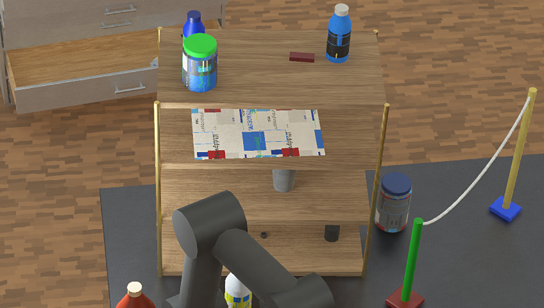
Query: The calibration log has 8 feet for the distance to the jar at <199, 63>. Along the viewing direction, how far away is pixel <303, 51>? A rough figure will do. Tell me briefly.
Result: 9 feet from the camera.
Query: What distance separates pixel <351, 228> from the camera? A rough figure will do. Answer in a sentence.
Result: That's 10 feet.
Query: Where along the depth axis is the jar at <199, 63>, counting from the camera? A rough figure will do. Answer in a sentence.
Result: That's given as 8 feet.
